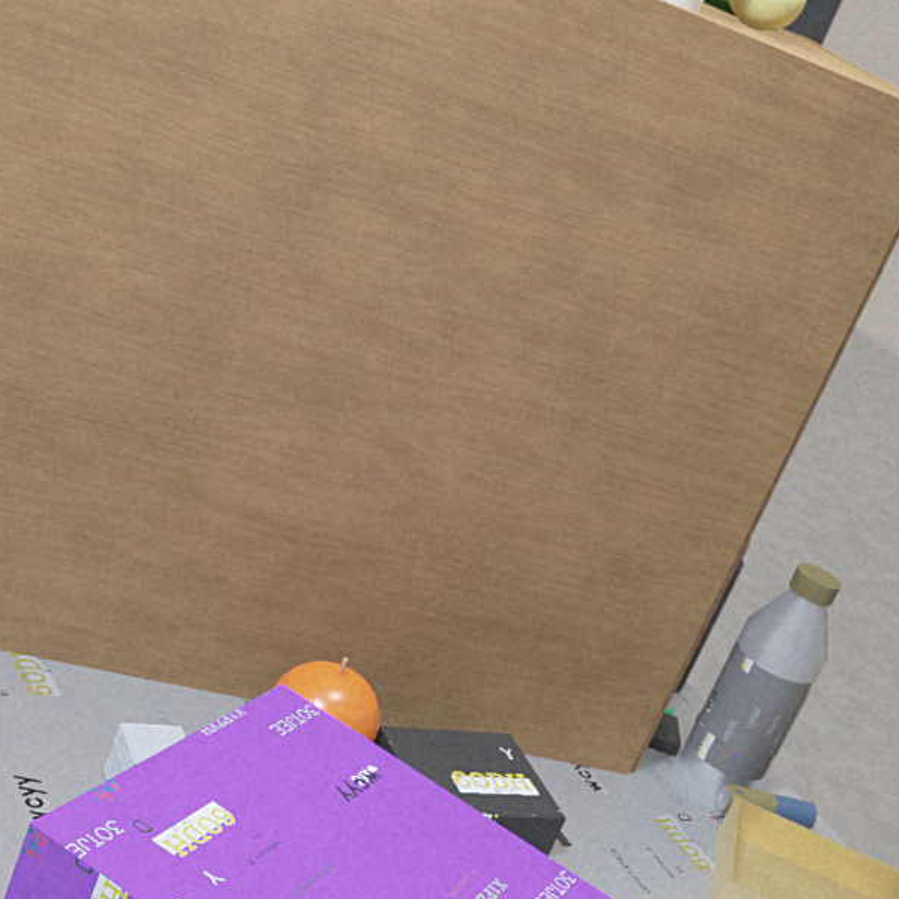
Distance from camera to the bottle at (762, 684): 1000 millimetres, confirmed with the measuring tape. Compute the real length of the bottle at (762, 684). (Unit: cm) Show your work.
Distance from the camera = 100.0 cm (from the question)
Endpoints: (711, 788), (823, 569)
Apparent size = √((823 − 711)² + (788 − 569)²) = 246 px
Focal length ≈ 1580 px
Actual size = distance from the camera × apparent size / focal length = 100.0 × 246 / 1580 = 15.6 cm
